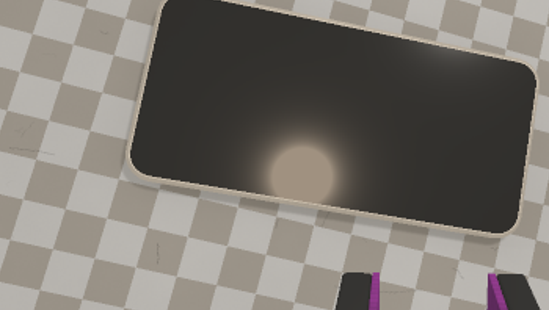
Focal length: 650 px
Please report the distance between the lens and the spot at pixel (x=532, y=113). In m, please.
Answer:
~0.247 m
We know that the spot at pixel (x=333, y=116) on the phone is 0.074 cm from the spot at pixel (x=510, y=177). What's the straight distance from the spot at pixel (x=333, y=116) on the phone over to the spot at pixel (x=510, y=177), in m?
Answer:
I think there's been a mix-up: it looks like 0.074 m, not 0.074 cm.
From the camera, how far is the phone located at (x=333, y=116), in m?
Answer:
~0.249 m
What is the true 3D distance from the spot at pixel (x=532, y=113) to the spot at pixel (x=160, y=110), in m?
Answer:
~0.144 m
